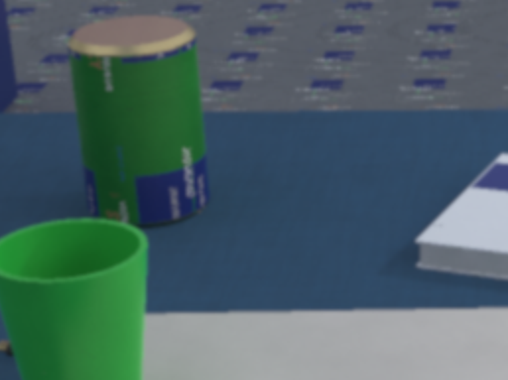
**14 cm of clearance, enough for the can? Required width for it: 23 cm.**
yep

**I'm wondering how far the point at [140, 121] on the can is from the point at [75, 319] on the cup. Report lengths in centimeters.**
25 cm

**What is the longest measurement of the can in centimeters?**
12 cm

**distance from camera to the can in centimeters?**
90 cm

